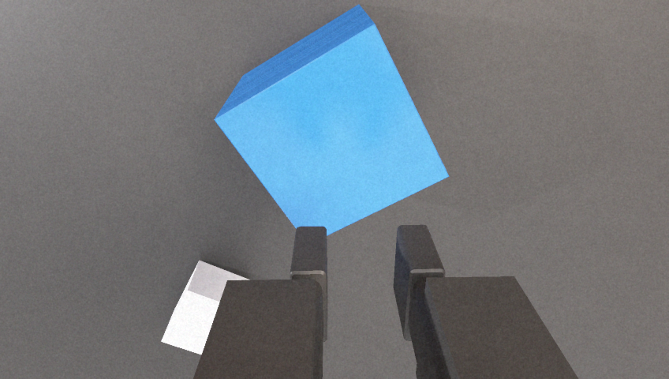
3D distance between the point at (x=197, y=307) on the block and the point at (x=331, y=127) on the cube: 13.4 cm
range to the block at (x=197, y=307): 21.5 cm
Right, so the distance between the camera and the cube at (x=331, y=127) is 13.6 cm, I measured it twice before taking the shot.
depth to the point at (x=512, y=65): 18.6 cm
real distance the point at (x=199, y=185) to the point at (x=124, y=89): 5.6 cm
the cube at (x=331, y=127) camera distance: 13.6 cm
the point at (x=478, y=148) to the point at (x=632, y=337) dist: 18.7 cm
